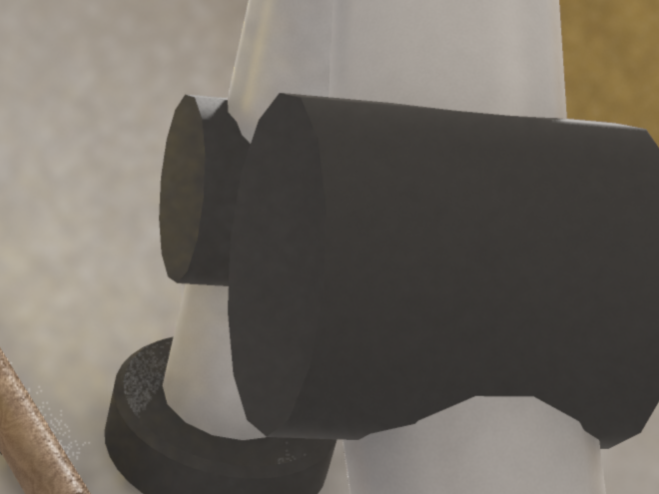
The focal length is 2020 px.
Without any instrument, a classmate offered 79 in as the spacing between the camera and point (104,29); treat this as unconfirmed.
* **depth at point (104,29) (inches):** 52.2
